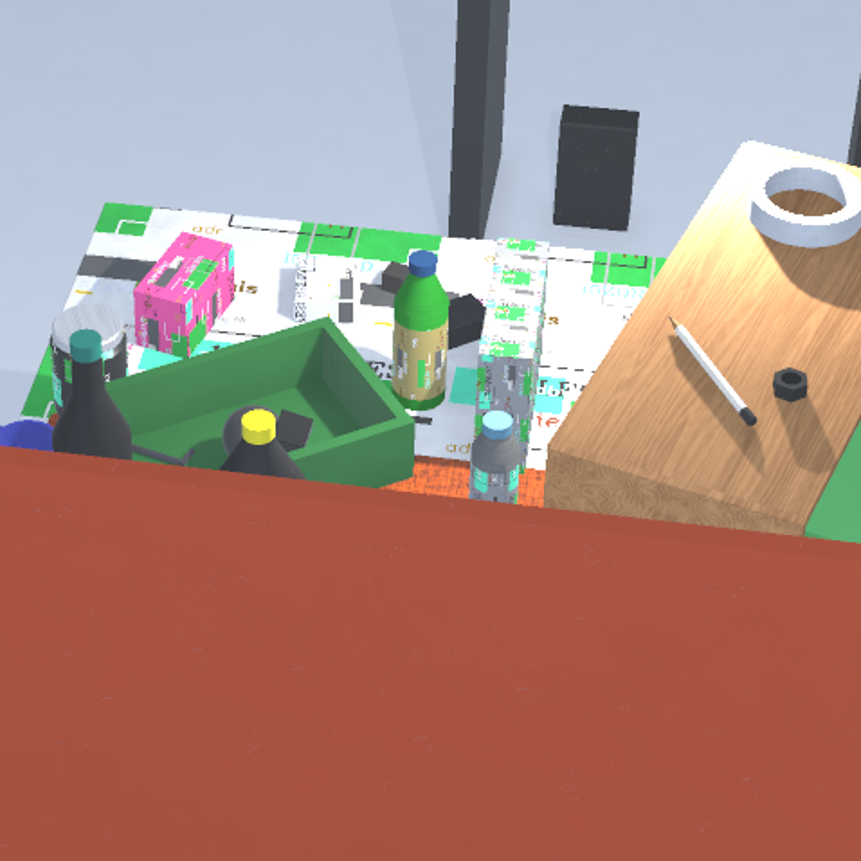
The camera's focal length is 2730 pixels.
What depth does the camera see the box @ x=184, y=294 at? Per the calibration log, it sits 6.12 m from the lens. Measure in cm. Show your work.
Distance from the camera = 612.0 cm (your figure)
There's nothing to calculate: the depth is 612.0 cm.
